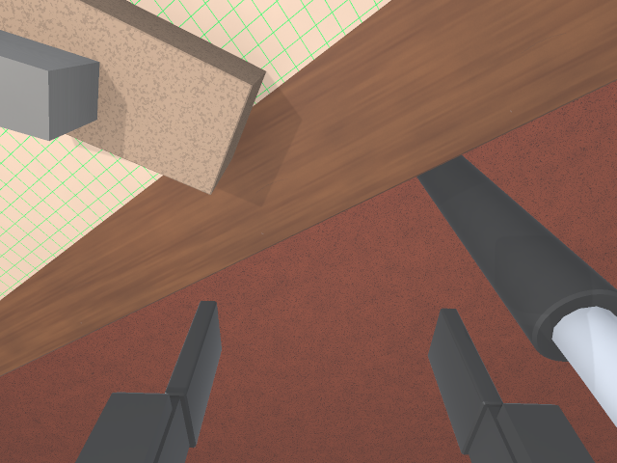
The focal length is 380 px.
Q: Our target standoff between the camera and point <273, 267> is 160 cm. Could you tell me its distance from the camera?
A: 134.3 cm
